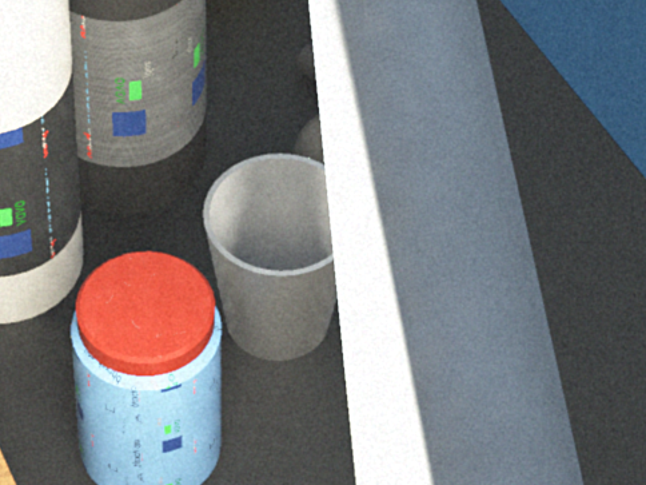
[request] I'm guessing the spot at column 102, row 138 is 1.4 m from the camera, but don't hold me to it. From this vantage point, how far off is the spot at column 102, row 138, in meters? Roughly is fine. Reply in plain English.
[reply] Roughly 1.5 m from the viewpoint.
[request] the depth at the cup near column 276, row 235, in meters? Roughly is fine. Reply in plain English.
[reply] 1.5 m.
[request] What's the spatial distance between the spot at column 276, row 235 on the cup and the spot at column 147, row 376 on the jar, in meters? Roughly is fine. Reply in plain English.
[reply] That's roughly 0.2 m.
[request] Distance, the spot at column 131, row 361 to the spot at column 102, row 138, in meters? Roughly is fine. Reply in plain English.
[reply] Somewhere around 0.2 m.
